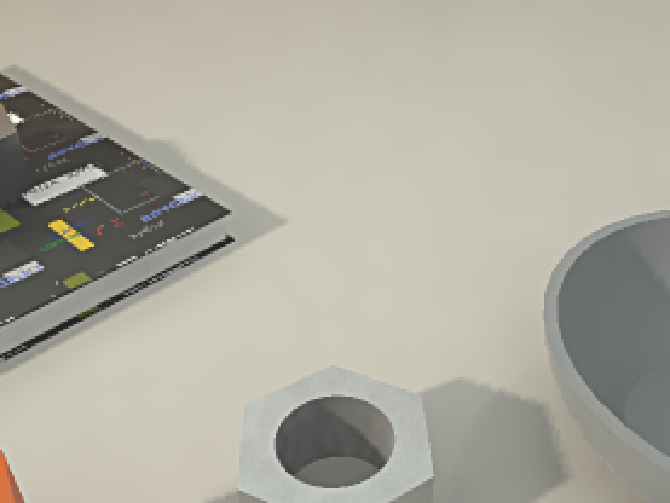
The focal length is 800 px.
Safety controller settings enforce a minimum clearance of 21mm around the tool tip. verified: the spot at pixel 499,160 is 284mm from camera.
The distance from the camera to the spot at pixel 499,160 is 284mm.
